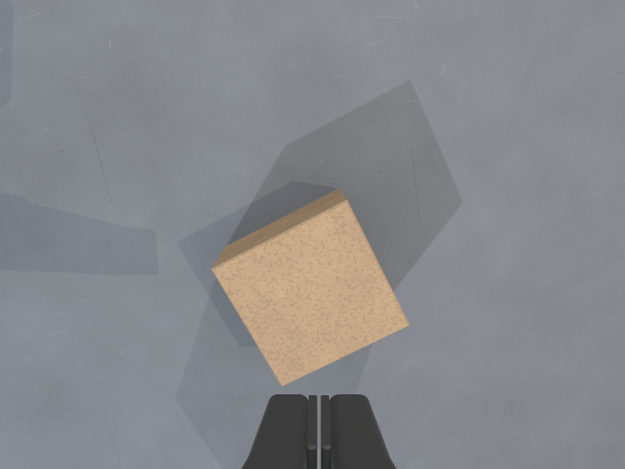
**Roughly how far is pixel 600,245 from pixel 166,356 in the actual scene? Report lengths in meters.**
Around 0.253 m, point to point.

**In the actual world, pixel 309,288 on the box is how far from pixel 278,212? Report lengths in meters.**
approx 0.052 m

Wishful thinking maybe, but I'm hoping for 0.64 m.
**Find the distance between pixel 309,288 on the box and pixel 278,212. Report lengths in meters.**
About 0.052 m, straight-line.

